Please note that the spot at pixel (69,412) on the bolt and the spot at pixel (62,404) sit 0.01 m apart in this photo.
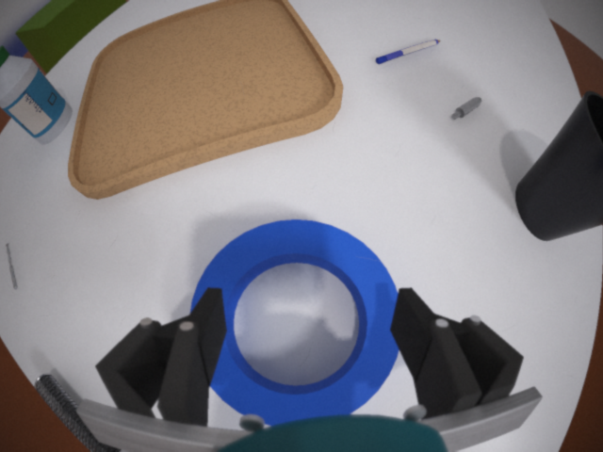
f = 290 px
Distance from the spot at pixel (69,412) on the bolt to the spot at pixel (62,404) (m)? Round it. Based on your figure, 0.01 m.
